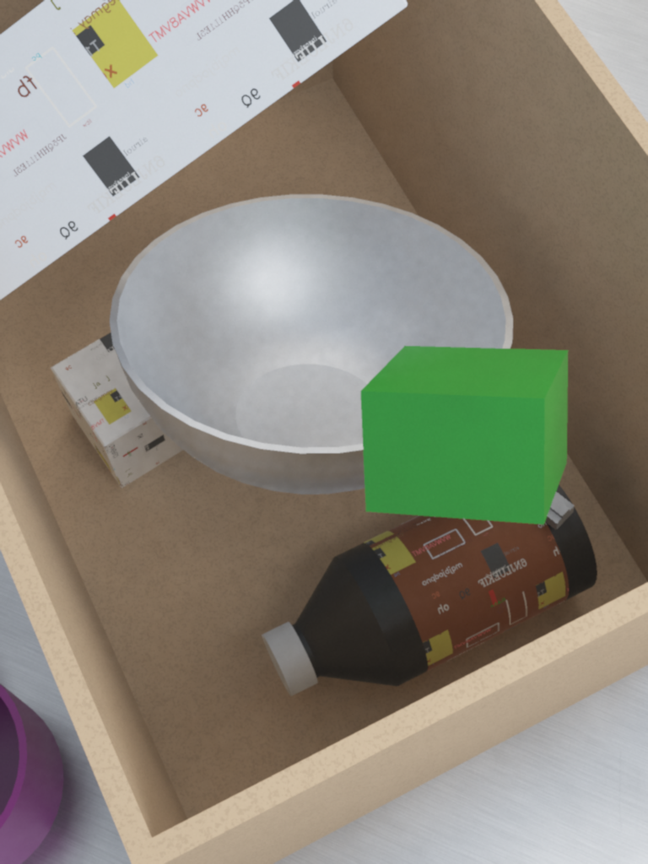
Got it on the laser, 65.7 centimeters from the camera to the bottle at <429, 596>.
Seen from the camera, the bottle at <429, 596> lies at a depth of 65.7 centimeters.
